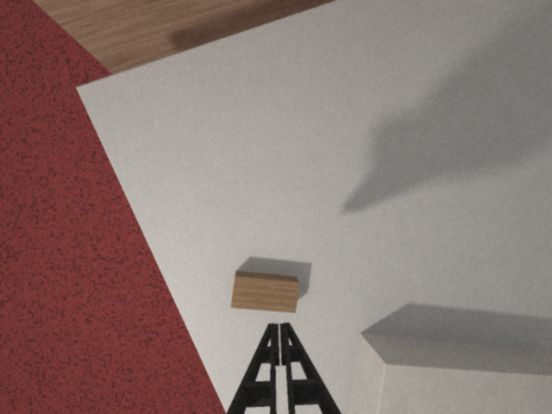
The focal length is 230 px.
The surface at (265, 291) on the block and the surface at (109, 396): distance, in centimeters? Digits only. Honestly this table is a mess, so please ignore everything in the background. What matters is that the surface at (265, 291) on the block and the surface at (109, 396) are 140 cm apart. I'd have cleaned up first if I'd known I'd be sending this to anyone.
140
